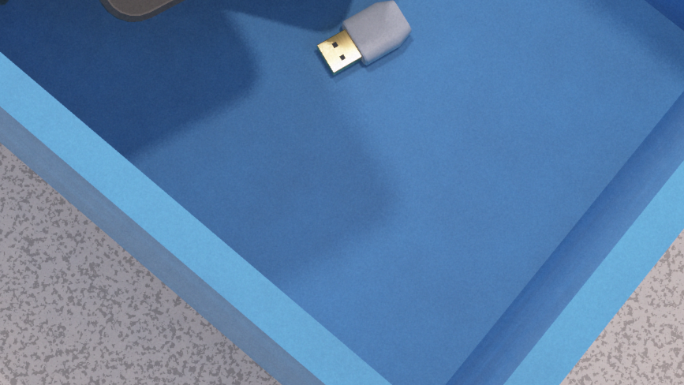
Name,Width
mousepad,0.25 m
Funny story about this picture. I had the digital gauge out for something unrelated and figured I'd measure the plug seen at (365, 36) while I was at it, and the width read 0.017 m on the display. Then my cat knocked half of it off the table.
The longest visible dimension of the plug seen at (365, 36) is 0.031 m.
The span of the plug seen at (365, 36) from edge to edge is 0.017 m.
